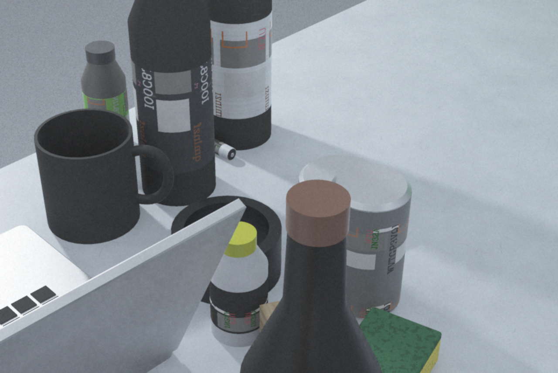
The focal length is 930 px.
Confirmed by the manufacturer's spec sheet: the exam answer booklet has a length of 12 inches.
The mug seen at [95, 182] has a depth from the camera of 33 inches.
